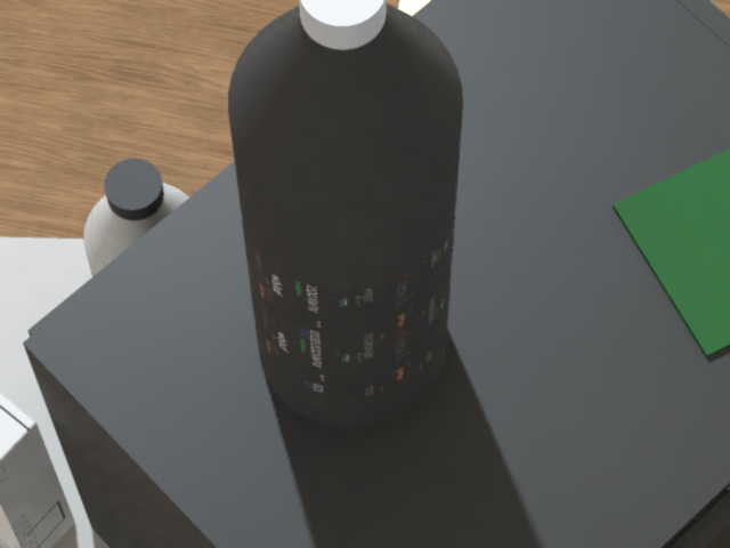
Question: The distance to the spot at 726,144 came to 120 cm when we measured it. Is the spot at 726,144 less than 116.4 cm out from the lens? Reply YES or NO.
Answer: NO

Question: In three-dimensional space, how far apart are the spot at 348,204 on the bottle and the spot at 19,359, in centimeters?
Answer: 62.3 cm

